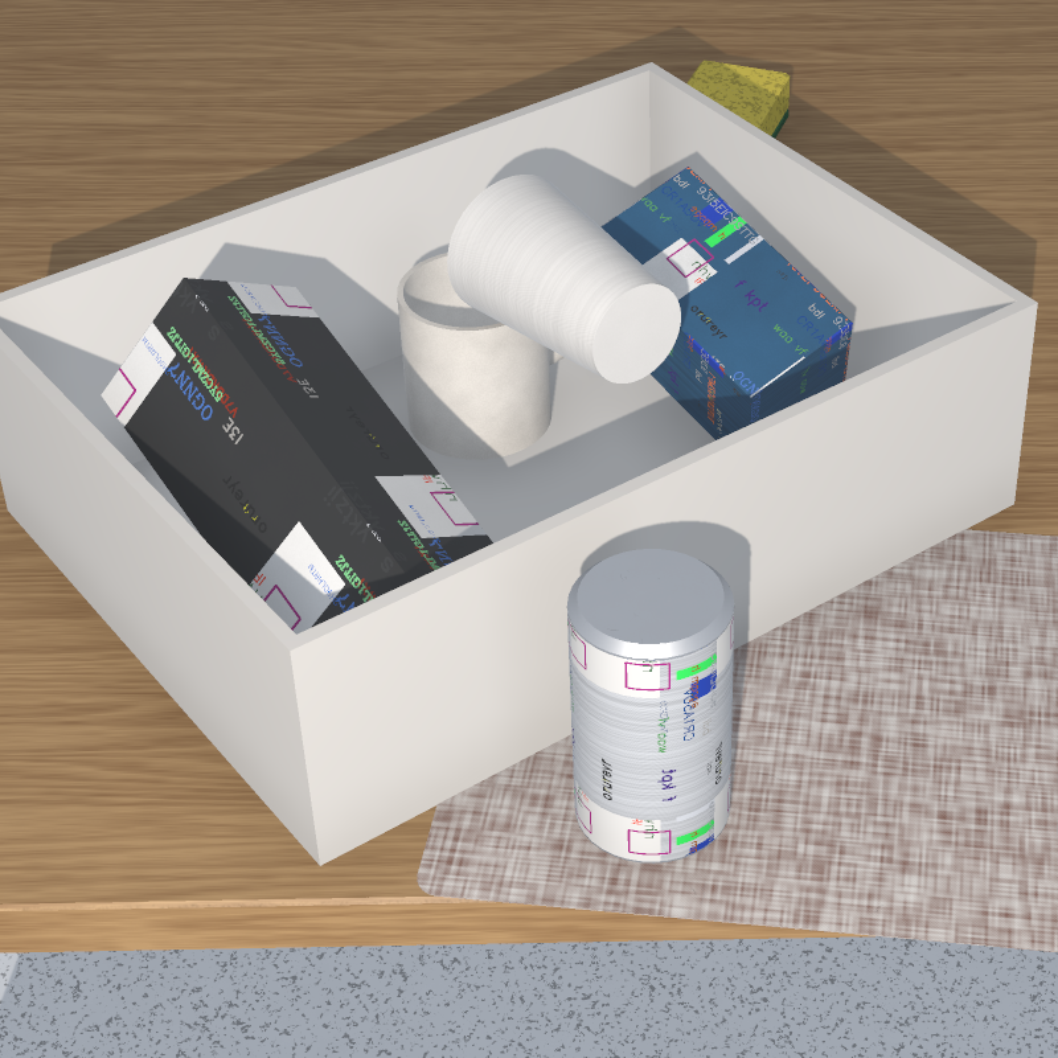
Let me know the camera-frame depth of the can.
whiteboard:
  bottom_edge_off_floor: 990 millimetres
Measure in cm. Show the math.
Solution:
True span ≈ 6.4 cm
Edges: (571, 706), (732, 706)
Span in the image = 732 - 571 = 161 px
Focal length ≈ 2310 px
Depth = focal length × true span / span in the image = 2310 × 6.4 / 161 = 91.8 cm
